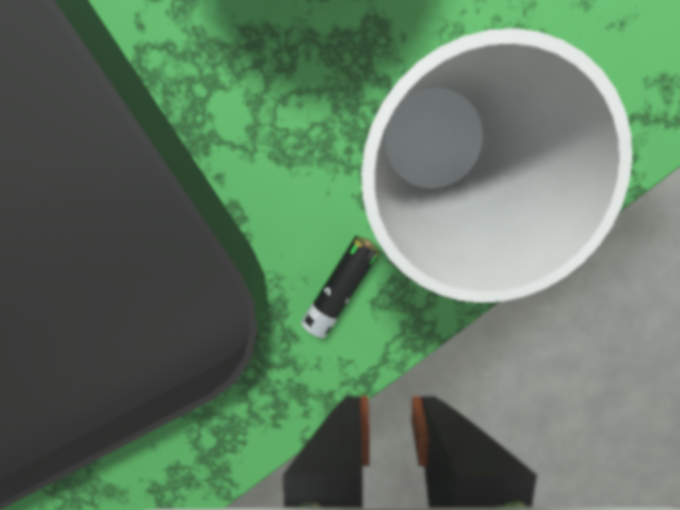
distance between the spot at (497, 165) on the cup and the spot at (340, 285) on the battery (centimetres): 8.6
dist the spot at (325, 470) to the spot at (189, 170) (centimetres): 16.2
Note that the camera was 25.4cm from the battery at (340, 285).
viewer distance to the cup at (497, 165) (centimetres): 22.2
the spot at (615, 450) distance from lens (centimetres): 123.7
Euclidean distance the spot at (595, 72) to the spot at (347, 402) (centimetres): 10.8
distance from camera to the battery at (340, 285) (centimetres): 25.4
